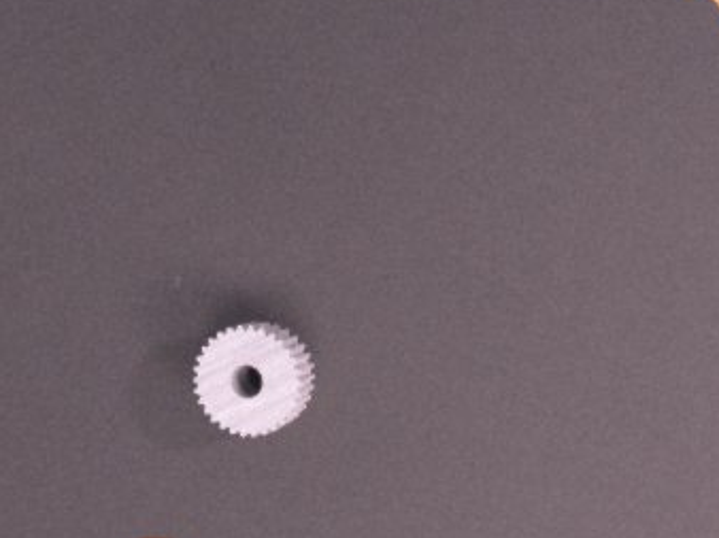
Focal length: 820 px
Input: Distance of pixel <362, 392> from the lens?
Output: 24.2 cm
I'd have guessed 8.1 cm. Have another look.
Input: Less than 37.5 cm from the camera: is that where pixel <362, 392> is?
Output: yes
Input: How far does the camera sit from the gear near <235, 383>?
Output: 24.2 cm
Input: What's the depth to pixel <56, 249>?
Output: 26.6 cm
